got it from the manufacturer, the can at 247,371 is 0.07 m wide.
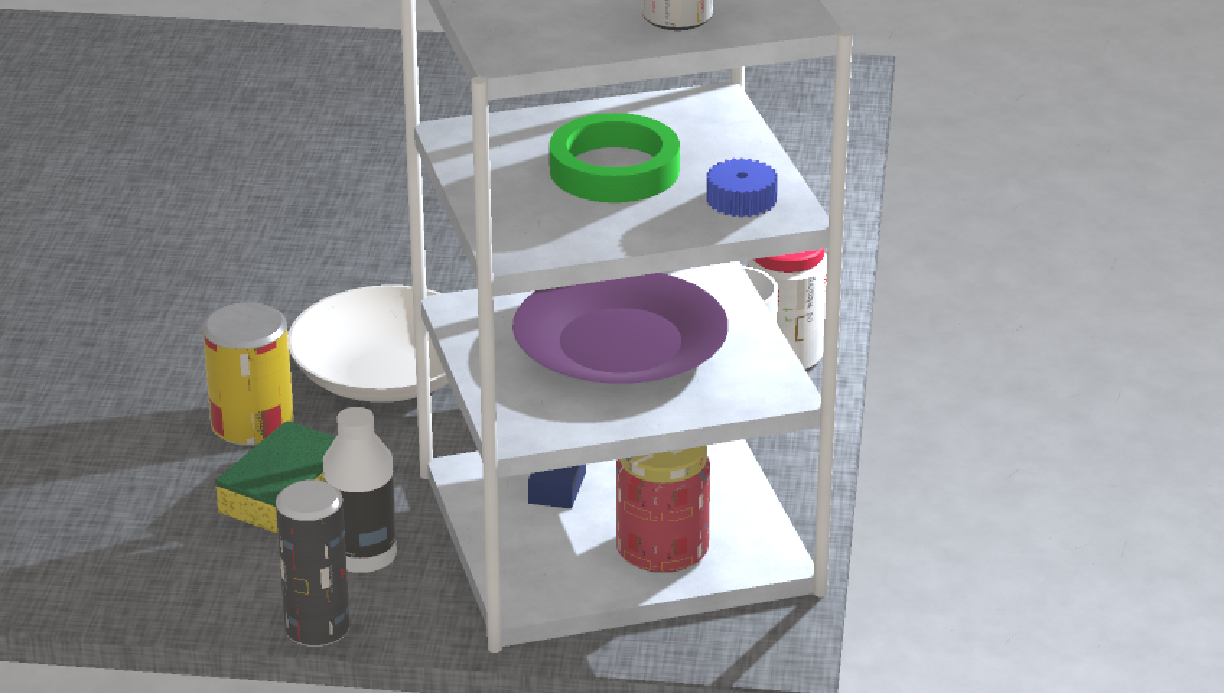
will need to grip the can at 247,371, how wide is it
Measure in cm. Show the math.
Physical size ≈ 7.0 cm (from the question)
There's nothing to calculate: the width is 7.0 cm.
